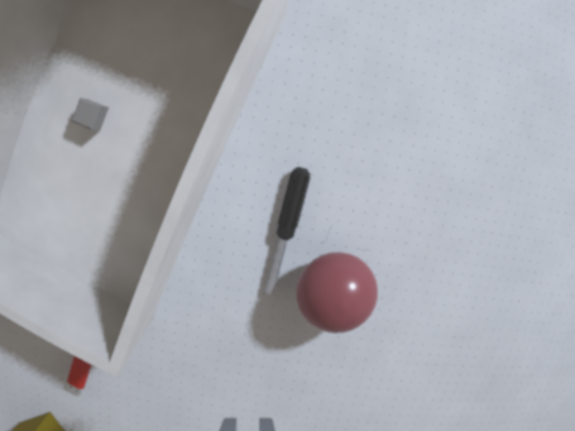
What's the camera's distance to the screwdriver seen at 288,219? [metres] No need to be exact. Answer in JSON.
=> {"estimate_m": 0.3}
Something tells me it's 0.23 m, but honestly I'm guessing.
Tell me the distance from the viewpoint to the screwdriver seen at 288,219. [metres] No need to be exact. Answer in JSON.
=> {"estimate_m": 0.3}
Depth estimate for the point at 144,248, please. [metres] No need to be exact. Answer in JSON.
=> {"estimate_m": 0.31}
